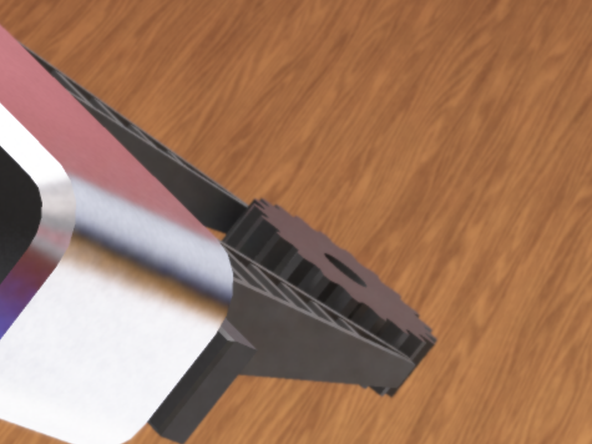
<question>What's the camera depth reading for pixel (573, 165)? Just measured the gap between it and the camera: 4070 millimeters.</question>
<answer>4070 millimeters.</answer>
